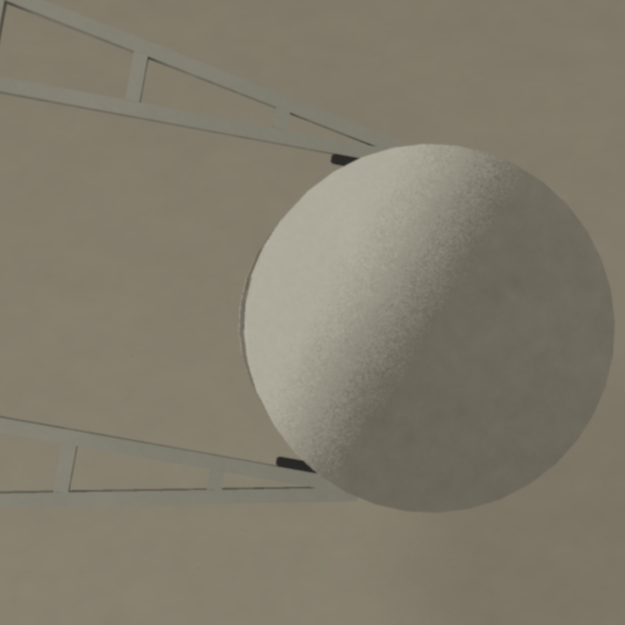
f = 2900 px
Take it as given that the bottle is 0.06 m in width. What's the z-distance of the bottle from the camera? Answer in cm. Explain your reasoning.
Actual span ~ 6.0 cm (from the question)
Endpoints: (284, 438), (577, 218)
Span in the image = sqrt((577 - 284)**2 + (438 - 218)**2) = 366 px
Distance = focal length * actual span / span in the image = 2900 * 6.0 / 366 = 47.5 cm
